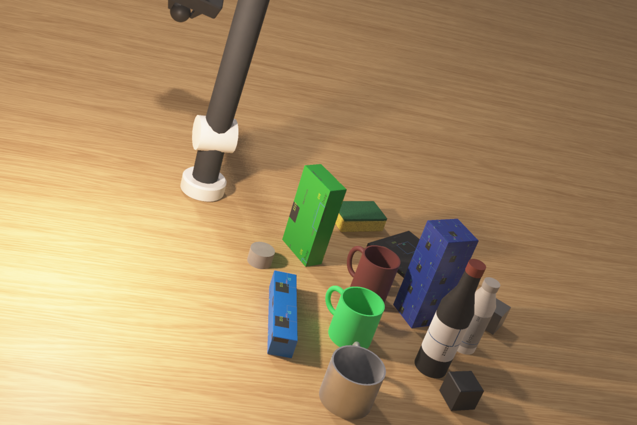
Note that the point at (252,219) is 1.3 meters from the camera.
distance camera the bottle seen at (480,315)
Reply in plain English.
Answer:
Depth: 1.12 meters.
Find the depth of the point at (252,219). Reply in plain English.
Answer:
Depth: 1.3 meters.
